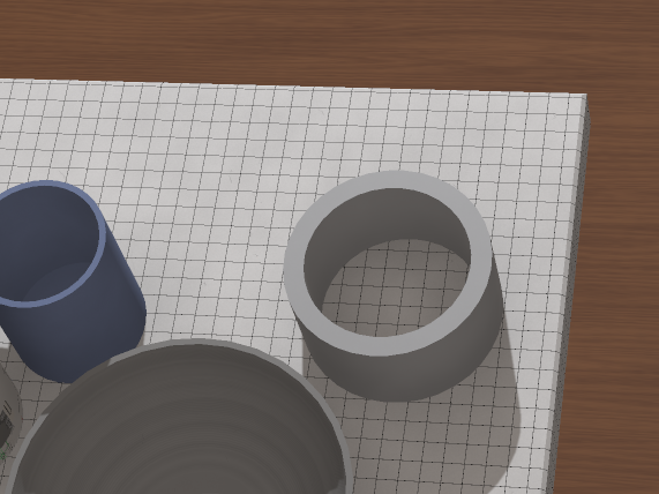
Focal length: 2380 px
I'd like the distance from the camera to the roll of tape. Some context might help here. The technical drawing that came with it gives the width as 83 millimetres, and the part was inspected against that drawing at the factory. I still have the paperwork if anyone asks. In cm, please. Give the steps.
True size = 8.3 cm (as stated)
Endpoints: (295, 319), (493, 253)
Apparent size = √((493 − 295)² + (319 − 253)²) = 209 px
Distance from the camera = focal length × true size ÷ apparent size = 2380 × 8.3 ÷ 209 = 94.5 cm
